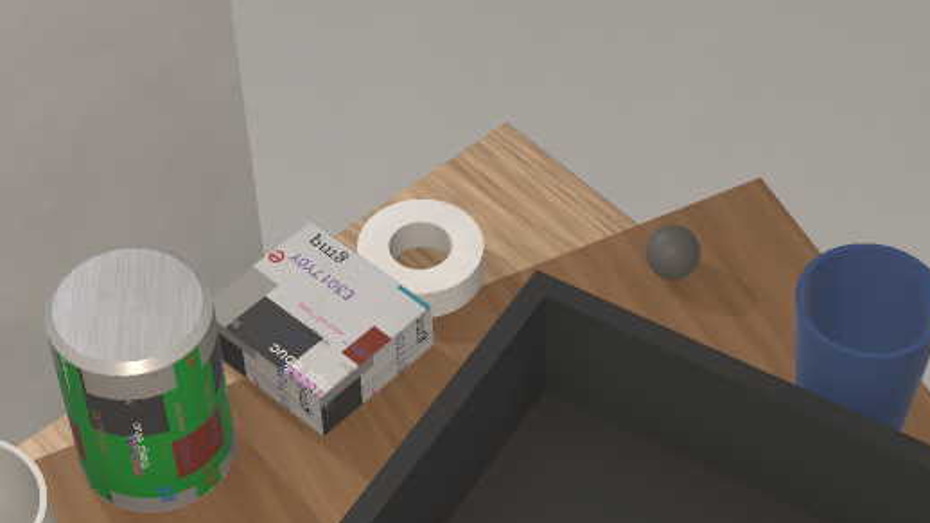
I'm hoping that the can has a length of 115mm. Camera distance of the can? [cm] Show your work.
True span ≈ 12.5 cm
Opposite edges: (113, 250), (177, 506)
Apparent span = √((177 − 113)² + (506 − 250)²) = 264 px
Focal length ≈ 2330 px
Depth = focal length × true span / apparent span = 2330 × 12.5 / 264 = 110.3 cm
